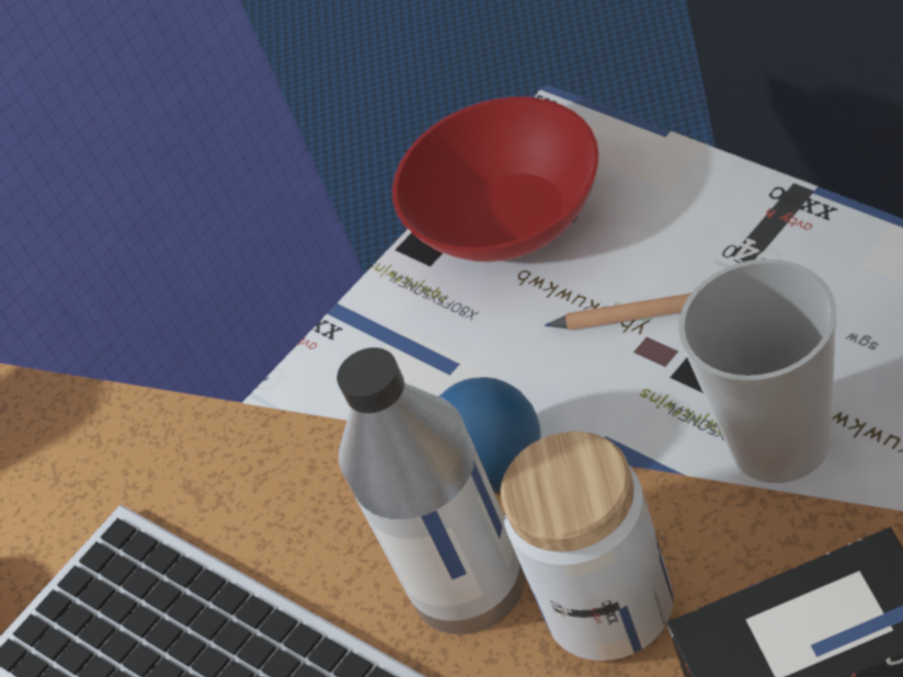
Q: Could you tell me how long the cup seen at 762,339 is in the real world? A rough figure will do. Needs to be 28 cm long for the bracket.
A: 12 cm
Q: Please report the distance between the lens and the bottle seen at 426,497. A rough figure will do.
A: 87 cm
